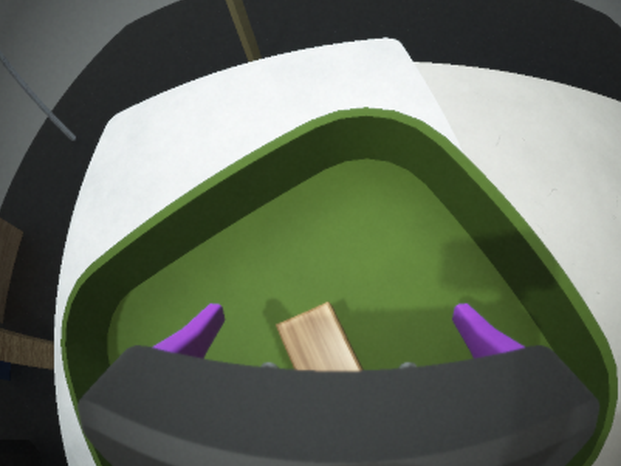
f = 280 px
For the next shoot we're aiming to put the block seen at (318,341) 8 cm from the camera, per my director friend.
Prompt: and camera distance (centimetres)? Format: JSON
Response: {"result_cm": 12.6}

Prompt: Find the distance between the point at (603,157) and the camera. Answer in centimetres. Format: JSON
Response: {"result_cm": 14.2}

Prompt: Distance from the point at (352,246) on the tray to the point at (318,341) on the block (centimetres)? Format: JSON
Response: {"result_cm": 5.9}

